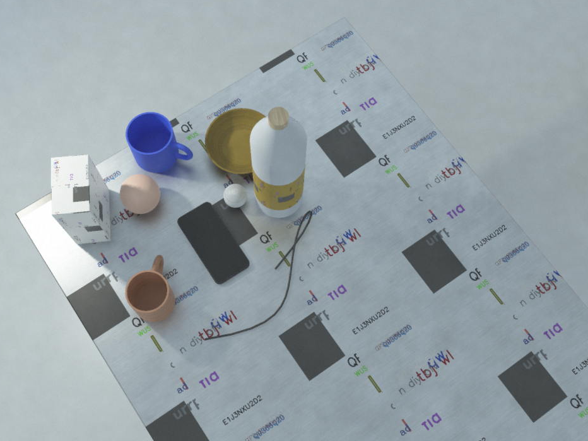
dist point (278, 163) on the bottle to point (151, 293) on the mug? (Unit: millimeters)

Estimated: 354 millimeters.

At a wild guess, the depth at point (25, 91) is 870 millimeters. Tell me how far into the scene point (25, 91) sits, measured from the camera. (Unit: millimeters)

2096 millimeters.

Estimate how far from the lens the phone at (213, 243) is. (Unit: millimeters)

Close to 1311 millimeters.

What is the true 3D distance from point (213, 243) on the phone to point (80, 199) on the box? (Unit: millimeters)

The distance is about 250 millimeters.

